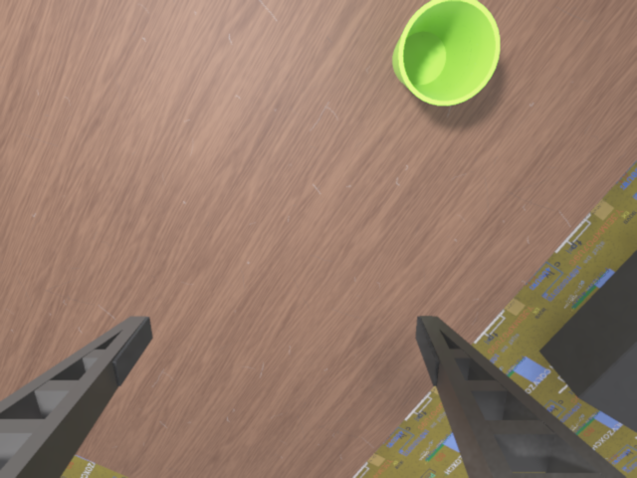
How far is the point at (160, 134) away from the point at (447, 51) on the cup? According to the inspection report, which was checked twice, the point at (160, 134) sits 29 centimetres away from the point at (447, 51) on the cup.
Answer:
29 centimetres
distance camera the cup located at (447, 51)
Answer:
39.4 centimetres
